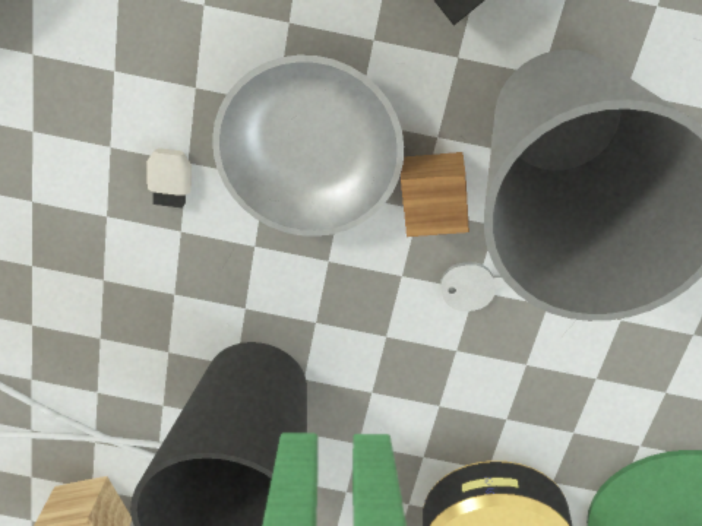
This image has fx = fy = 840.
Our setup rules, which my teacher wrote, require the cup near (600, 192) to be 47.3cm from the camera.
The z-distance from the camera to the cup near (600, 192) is 36.5cm.
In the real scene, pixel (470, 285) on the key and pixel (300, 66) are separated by 14cm, point to point.
